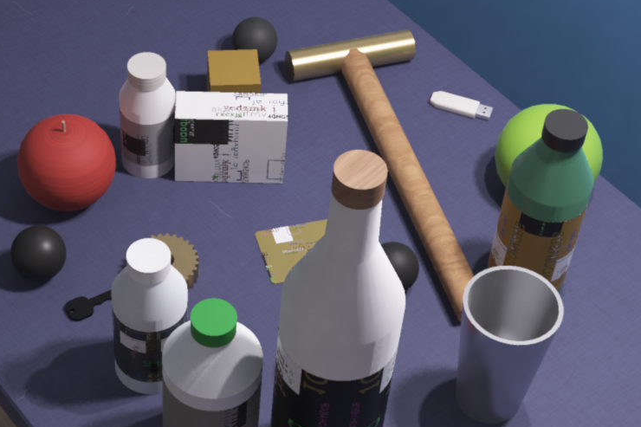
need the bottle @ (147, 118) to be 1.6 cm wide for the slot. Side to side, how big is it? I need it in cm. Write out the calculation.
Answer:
Depth ≈ 121.2 cm
Opposite edges: (119, 115), (174, 115)
Apparent size = 174 − 119 = 55 px
Focal length ≈ 1530 px
Physical size = depth × apparent size / focal length = 121.2 × 55 / 1530 = 4.4 cm
